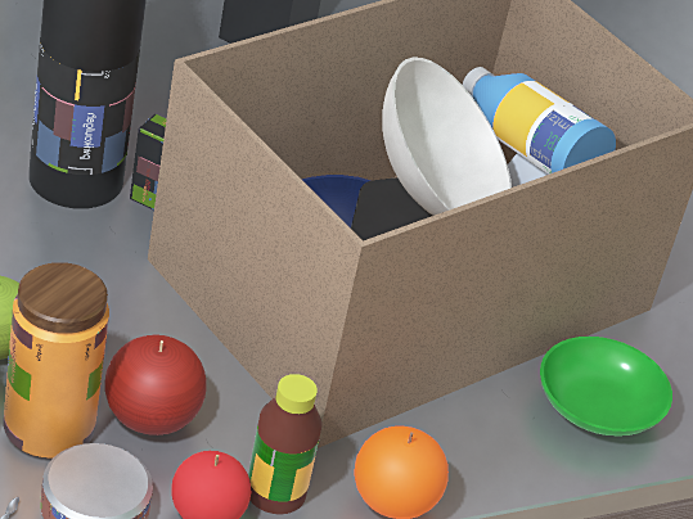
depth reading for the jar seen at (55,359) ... 1.6 metres.
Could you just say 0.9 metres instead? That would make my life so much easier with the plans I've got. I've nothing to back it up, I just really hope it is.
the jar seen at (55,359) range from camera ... 1.6 metres.
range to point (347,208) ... 1.9 metres.
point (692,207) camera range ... 2 metres.
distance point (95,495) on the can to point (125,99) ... 0.4 metres.
